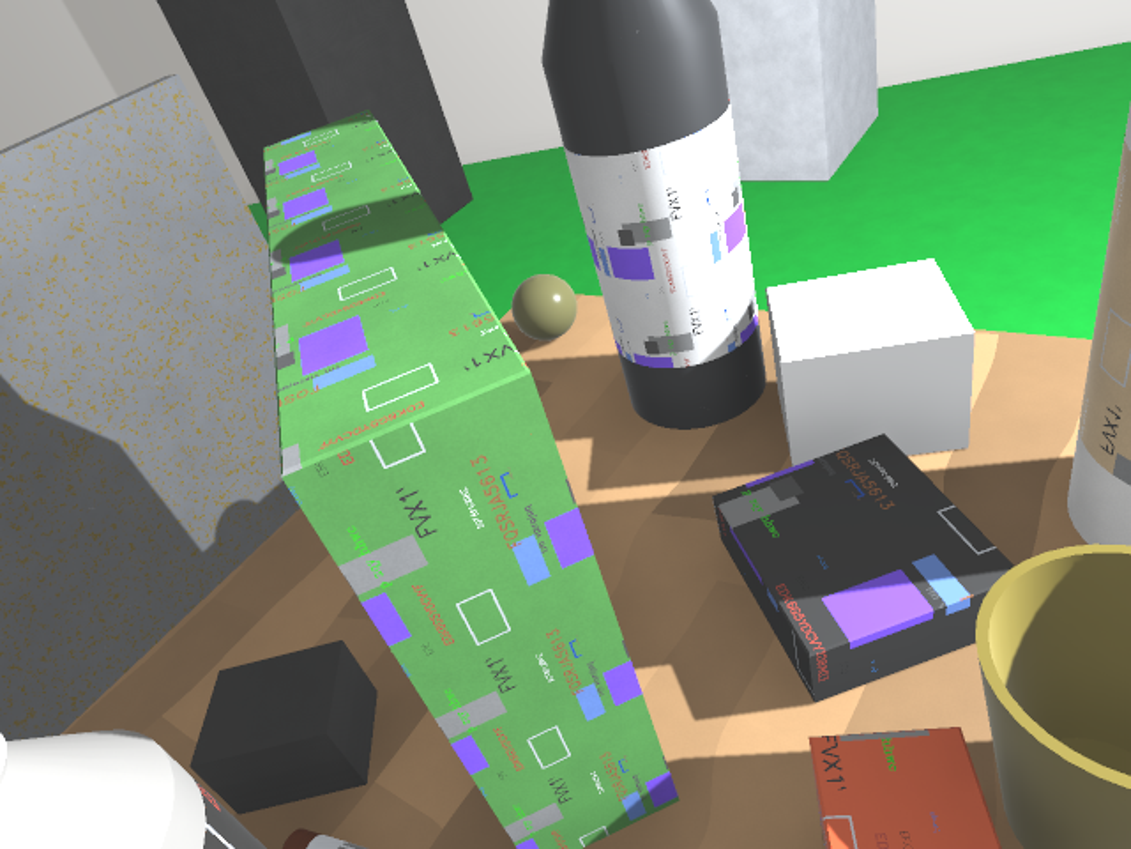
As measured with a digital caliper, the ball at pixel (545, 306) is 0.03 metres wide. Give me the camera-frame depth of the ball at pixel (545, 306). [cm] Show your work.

True span ≈ 3.0 cm (your figure)
Edge pixels: (515, 292), (572, 321)
Span in the image = √((572 − 515)² + (321 − 292)²) = 64 px
Focal length ≈ 800 px
Depth = focal length × true span ÷ span in the image = 800 × 3.0 ÷ 64 = 37.5 cm
